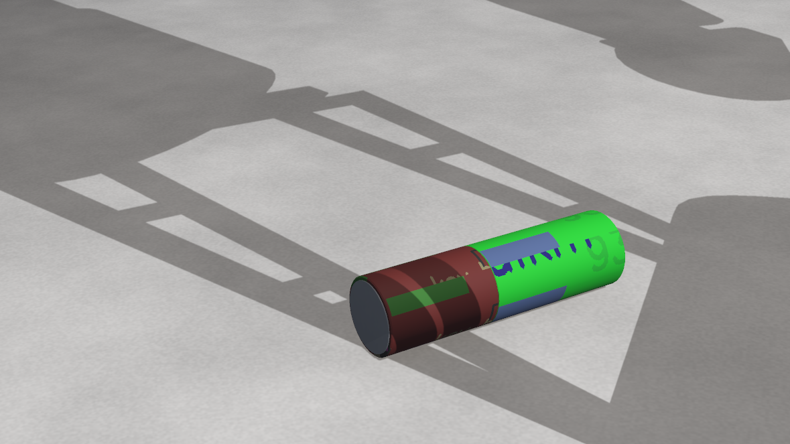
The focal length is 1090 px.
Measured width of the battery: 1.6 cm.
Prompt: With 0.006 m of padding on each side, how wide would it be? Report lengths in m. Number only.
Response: 0.028

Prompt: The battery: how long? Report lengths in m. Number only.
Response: 0.06

